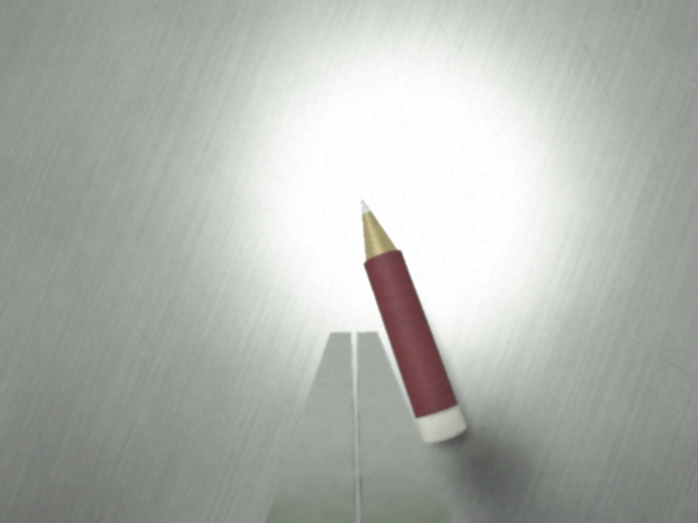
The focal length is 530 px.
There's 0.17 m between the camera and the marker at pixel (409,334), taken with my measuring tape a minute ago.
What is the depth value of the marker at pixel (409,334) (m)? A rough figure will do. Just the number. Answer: 0.17
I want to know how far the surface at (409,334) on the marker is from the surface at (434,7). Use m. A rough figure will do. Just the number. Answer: 0.12
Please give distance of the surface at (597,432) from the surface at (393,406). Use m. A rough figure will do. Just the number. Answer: 0.13
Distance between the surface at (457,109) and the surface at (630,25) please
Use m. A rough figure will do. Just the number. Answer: 0.06
